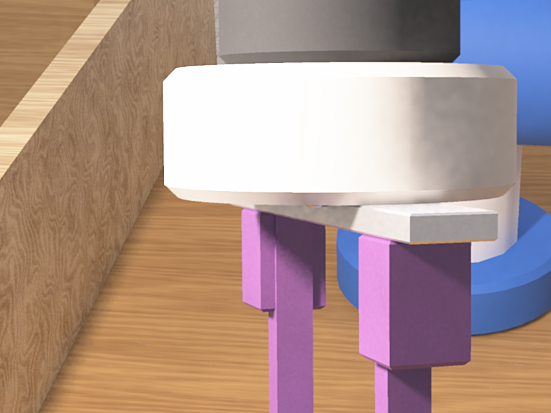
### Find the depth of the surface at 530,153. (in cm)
104.3

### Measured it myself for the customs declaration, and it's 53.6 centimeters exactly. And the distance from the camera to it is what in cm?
53.6

